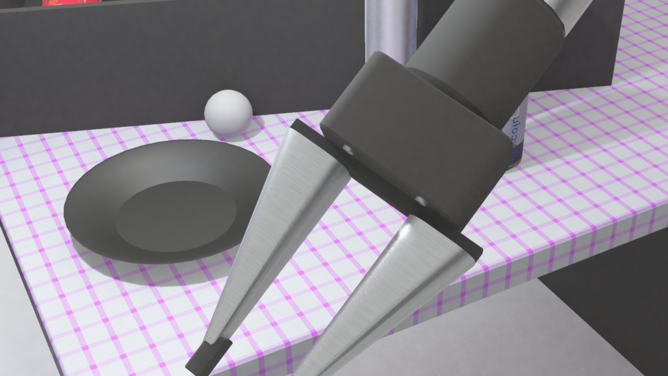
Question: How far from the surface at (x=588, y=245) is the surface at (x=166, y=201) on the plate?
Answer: Around 0.337m

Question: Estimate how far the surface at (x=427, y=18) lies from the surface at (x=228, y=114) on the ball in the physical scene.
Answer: Around 0.198m

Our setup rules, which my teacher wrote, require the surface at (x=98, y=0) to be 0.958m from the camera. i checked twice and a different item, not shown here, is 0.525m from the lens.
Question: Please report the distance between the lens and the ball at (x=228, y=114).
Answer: Around 0.837m

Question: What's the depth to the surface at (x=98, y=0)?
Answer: Around 1.014m

